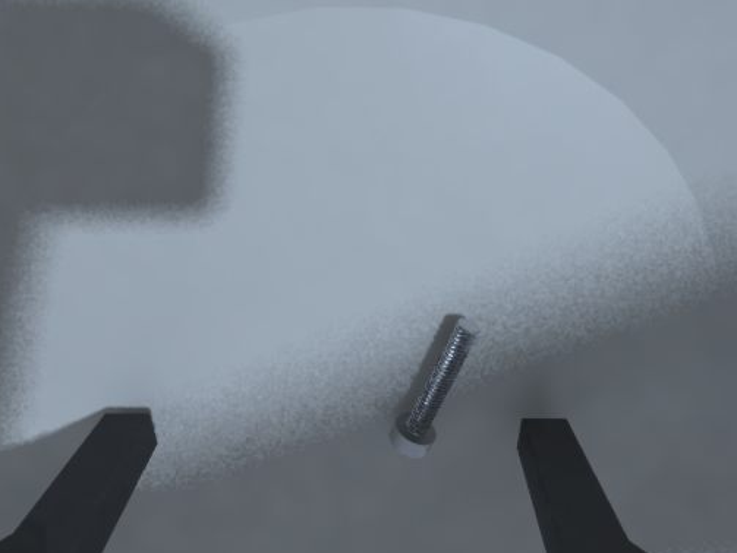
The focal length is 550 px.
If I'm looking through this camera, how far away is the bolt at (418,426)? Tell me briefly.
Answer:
5 inches from the camera.
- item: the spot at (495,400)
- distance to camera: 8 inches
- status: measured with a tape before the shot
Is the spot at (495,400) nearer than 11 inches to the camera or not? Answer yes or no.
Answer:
Yes.
